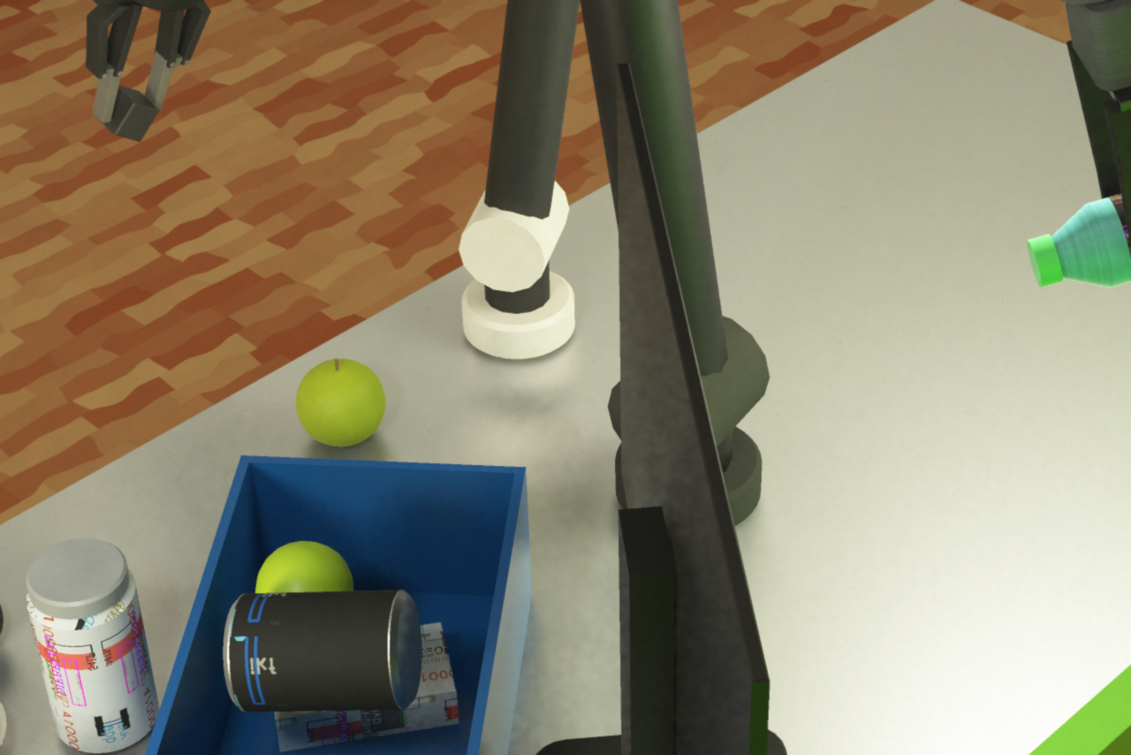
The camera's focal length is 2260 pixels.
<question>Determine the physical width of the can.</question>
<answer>0.07 metres</answer>
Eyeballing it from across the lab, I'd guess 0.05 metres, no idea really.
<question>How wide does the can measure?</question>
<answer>0.07 metres</answer>
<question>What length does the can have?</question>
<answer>0.12 metres</answer>
